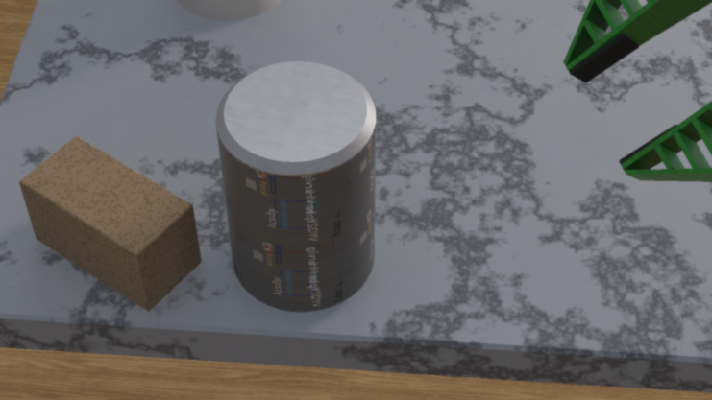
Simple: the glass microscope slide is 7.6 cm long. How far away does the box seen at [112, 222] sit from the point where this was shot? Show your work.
True size ≈ 9.4 cm
Opposite edges: (34, 170), (190, 271)
Apparent size = √((190 − 34)² + (271 − 170)²) = 186 px
Focal length ≈ 1290 px
Distance from the camera = focal length × true size / apparent size = 1290 × 9.4 / 186 = 65.2 cm
